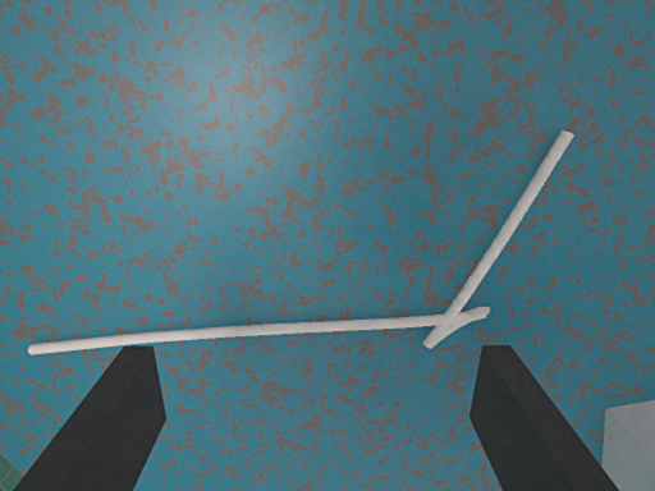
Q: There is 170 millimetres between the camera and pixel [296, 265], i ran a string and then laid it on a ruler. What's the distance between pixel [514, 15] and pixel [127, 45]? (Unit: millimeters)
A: roughly 139 millimetres
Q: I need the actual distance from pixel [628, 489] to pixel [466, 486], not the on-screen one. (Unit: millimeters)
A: roughly 77 millimetres
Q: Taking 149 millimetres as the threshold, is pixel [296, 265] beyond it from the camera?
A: yes
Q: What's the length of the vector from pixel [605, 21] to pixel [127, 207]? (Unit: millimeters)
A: roughly 194 millimetres
